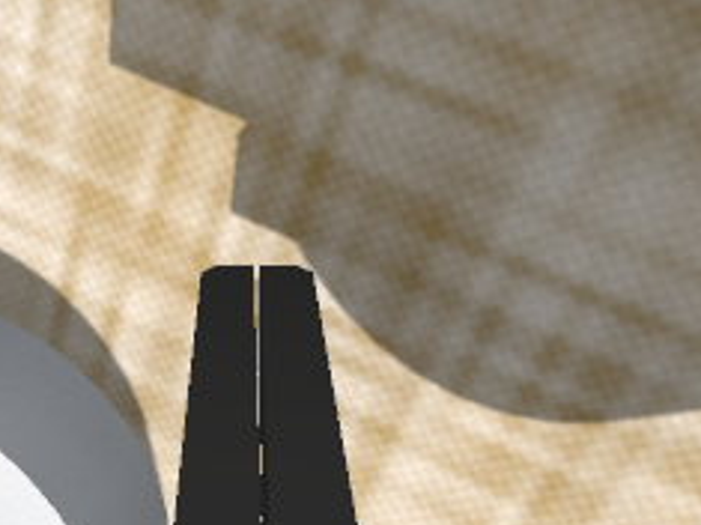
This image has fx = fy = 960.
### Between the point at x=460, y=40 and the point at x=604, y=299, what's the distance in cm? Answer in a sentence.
I get 3.3 cm.

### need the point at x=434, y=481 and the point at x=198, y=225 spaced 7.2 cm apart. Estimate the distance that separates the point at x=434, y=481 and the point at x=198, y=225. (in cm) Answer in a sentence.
My estimate is 4.5 cm.

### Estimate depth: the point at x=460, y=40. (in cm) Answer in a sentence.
Its depth is about 10 cm.

